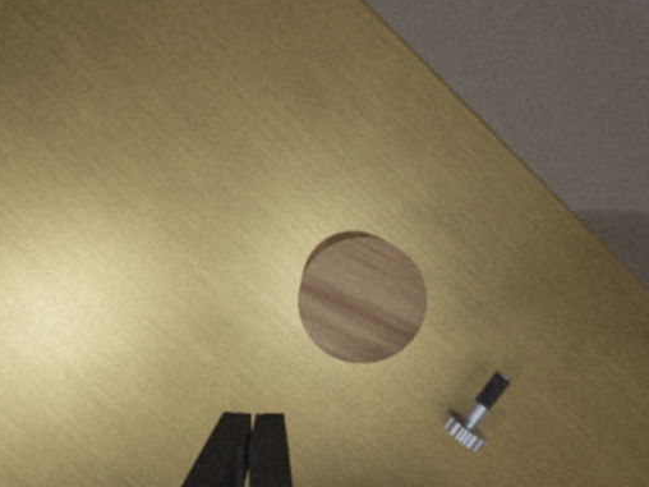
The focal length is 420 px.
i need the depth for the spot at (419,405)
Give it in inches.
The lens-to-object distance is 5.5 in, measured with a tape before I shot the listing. It's 5.5 in, as stated.
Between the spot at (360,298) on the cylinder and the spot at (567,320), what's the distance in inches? Straight line: 3 in.
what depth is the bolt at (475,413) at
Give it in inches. The depth is 5.1 in.
